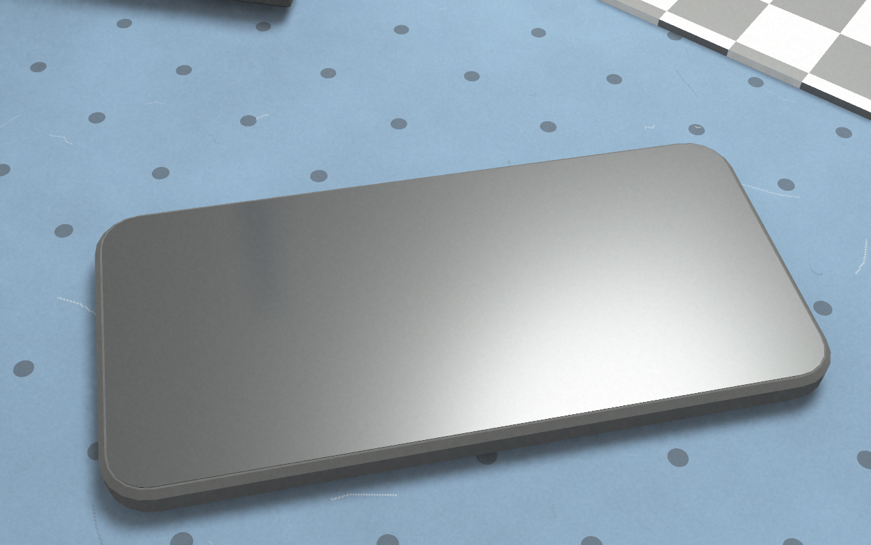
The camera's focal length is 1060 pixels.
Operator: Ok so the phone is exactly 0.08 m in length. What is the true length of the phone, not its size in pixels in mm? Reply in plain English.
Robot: The longest visible dimension of the phone is 80 millimeters.
